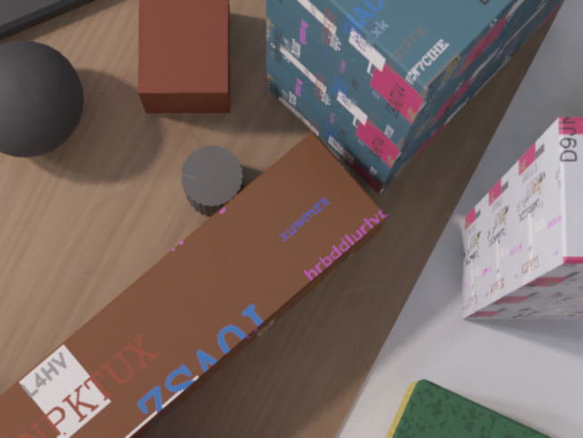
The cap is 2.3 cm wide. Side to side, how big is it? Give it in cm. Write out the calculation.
True size ≈ 2.3 cm (as stated)
Answer: 2.3 cm
